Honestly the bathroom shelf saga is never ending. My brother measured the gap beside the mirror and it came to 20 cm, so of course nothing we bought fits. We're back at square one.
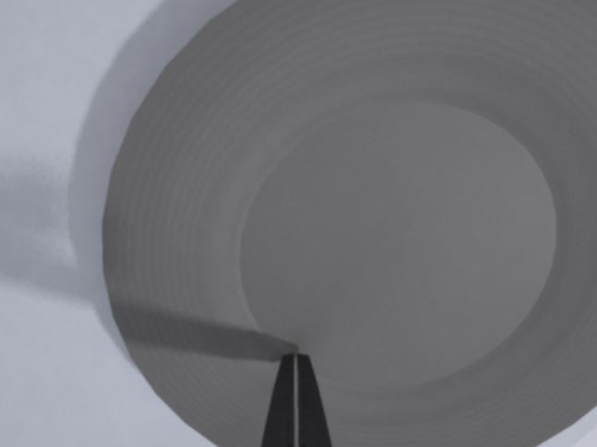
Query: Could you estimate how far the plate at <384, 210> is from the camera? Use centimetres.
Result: around 14.7 cm
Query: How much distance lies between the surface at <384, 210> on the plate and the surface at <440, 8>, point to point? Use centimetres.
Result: around 6.2 cm
